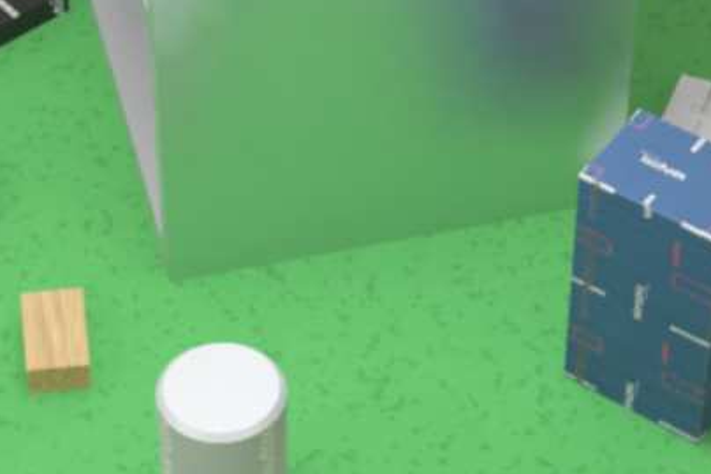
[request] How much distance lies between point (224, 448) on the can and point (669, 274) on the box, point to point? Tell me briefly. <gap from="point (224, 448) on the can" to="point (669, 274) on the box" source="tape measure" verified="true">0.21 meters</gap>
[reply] 0.21 meters, as you mentioned.
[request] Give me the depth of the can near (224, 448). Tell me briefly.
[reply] 1.26 meters.
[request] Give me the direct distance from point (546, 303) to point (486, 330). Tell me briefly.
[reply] Straight line: 0.03 meters.
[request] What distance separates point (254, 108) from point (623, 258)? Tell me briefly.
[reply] Straight line: 0.19 meters.
